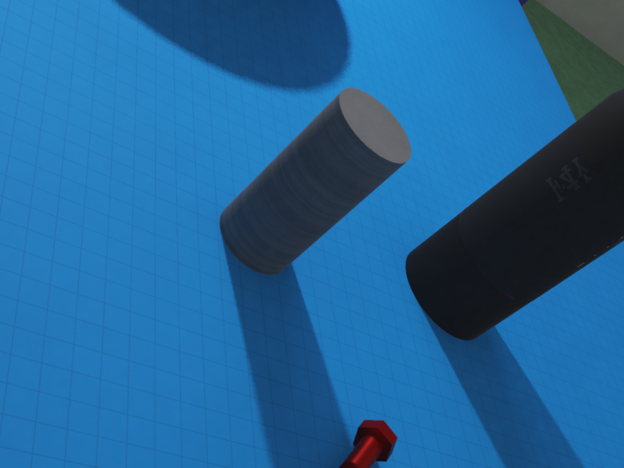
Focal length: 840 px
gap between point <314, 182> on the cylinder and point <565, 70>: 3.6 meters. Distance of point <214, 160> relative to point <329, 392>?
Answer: approximately 0.137 meters
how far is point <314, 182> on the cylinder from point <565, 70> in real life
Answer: 3.6 meters
